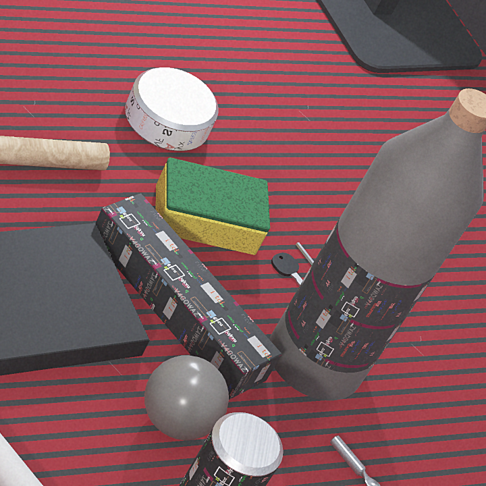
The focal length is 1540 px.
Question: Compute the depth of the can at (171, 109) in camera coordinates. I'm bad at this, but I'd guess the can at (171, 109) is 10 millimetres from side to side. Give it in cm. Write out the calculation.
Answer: Real size ≈ 8.3 cm
Edge pixels: (131, 90), (211, 128)
Size in the image = √((211 − 131)² + (128 − 90)²) = 89 px
Depth = focal length × real size ÷ size in the image = 1540 × 8.3 ÷ 89 = 143.6 cm
